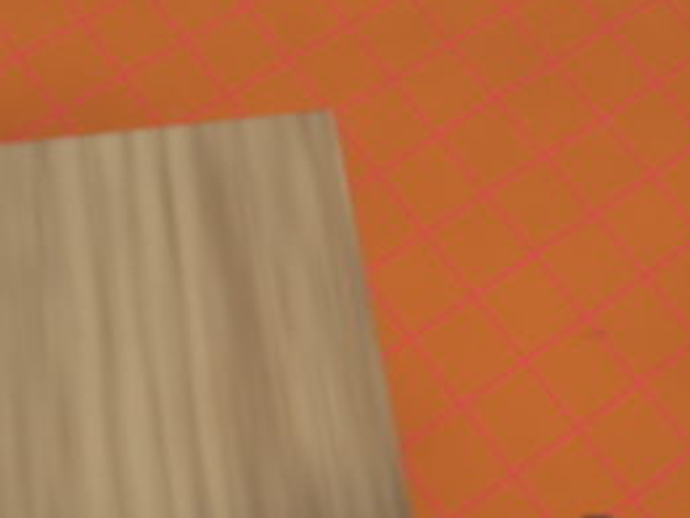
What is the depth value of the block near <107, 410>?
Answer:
Relative to the camera, the block near <107, 410> sits at a depth of 109 millimeters.
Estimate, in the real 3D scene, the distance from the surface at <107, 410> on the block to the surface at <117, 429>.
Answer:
The vector from the surface at <107, 410> on the block to the surface at <117, 429> has a length of 2 millimeters.
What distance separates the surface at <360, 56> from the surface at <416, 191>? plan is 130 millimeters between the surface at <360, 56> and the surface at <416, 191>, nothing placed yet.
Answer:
The 3D distance between the surface at <360, 56> and the surface at <416, 191> comes to 25 millimeters.
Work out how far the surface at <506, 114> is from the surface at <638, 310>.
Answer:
The straight-line distance between the surface at <506, 114> and the surface at <638, 310> is 38 millimeters.
